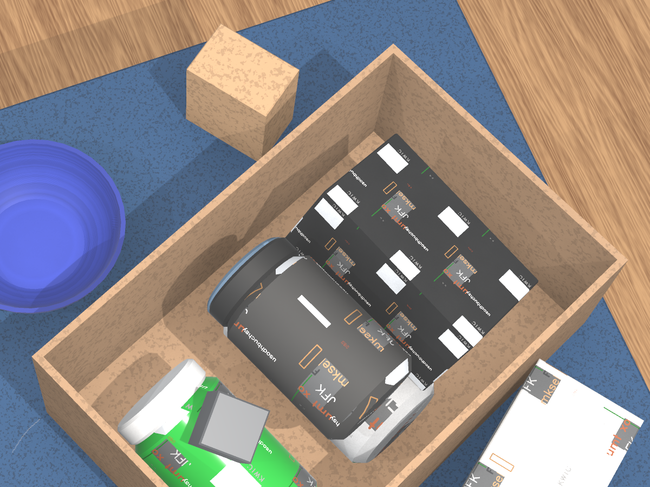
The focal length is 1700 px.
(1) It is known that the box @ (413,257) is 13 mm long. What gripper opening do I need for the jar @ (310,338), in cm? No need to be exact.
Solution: about 7 cm
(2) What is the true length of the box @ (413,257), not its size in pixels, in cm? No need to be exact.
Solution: 13 mm can't be right. It looks like about 13 cm.
